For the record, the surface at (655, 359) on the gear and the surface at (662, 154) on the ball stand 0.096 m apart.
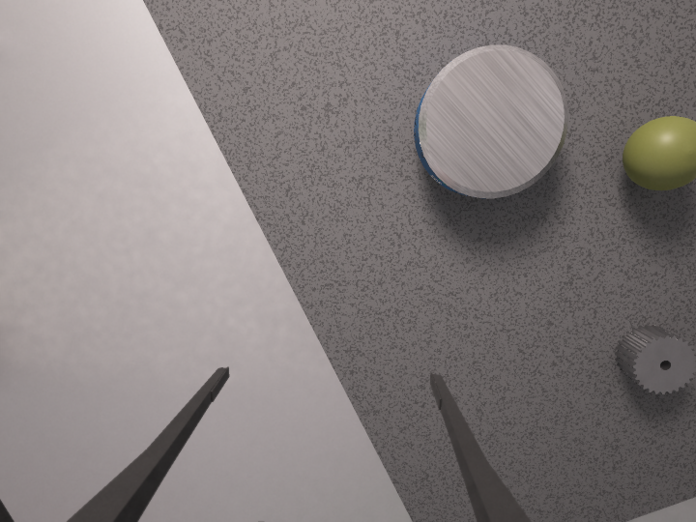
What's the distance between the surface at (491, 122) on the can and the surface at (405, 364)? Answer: 0.126 m
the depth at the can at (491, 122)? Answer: 0.183 m
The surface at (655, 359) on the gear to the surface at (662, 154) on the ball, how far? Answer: 0.096 m
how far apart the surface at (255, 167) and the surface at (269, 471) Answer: 0.167 m
